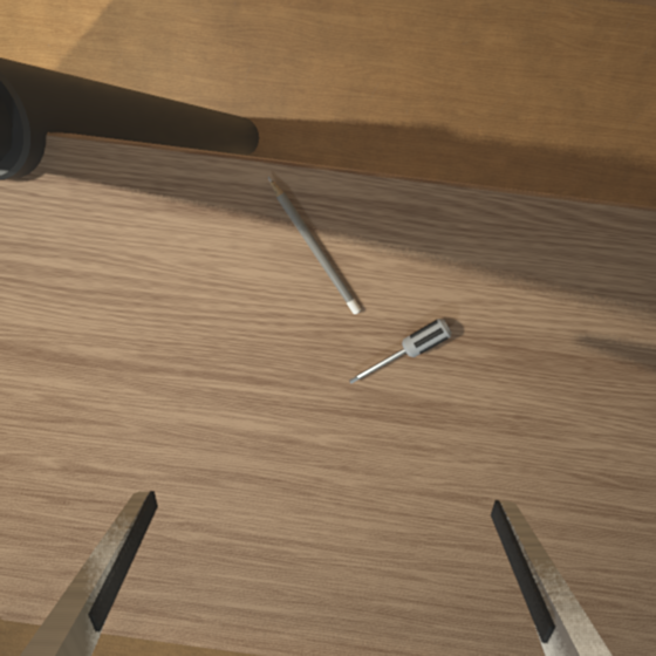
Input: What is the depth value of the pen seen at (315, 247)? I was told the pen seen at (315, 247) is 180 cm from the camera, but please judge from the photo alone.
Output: Around 33.4 cm.
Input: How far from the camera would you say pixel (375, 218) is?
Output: Around 32.8 cm.
